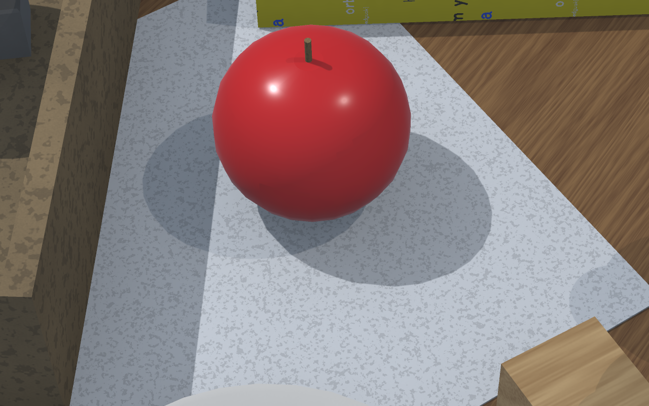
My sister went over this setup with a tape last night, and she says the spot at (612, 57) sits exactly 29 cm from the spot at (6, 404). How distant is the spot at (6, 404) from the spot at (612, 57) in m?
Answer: 0.29
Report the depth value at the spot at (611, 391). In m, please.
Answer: 0.529
